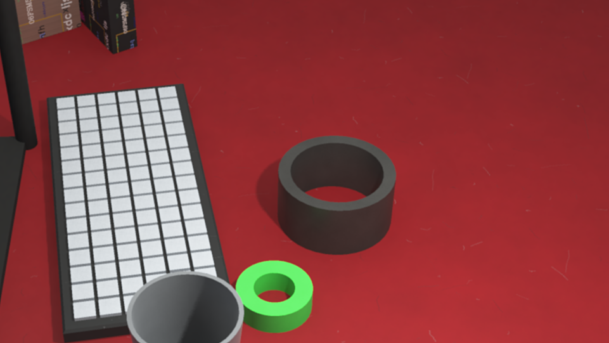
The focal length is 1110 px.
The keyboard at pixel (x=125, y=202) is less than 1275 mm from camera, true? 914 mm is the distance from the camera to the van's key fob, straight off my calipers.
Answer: Yes.
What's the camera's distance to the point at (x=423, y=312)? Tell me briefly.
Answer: Depth: 855 mm.
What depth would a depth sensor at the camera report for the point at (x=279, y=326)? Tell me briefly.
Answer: Close to 829 mm.
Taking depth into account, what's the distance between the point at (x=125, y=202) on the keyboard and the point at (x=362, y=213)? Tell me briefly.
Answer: Around 198 mm, point to point.
